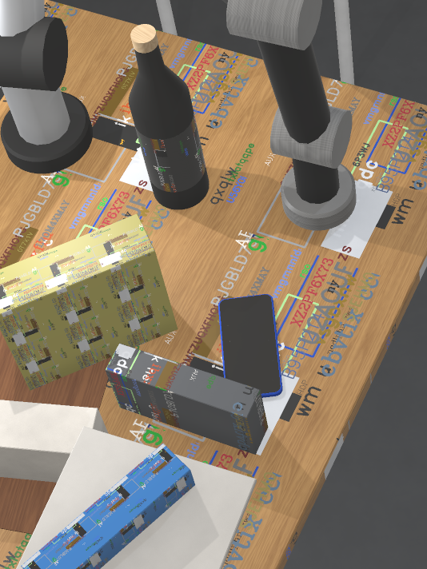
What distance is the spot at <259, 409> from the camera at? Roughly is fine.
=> That's 165 cm.
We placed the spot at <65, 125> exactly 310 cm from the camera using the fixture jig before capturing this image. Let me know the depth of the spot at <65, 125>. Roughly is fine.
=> 310 cm, going by the figure you gave.
